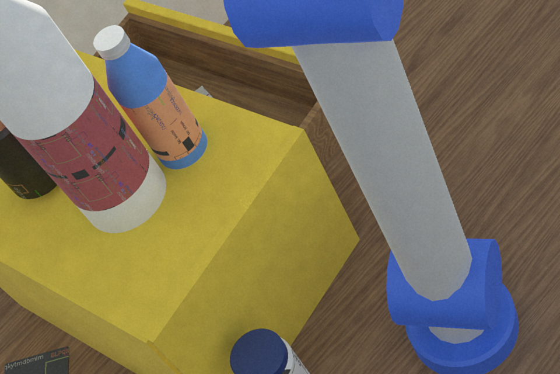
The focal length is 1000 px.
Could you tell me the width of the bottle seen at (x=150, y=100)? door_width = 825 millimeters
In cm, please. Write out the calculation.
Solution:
Depth ≈ 93.3 cm
Endpoints: (125, 111), (171, 80)
Size in the image = √((171 - 125)² + (111 - 80)²) = 55 px
True size = depth × size in the image / focal length = 93.3 × 55 / 1000 = 5.1 cm
